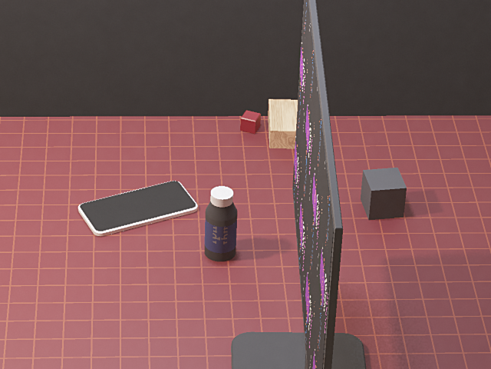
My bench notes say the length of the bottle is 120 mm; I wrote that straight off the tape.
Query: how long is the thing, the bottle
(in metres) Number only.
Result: 0.12
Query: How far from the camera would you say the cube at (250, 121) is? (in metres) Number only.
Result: 2.94
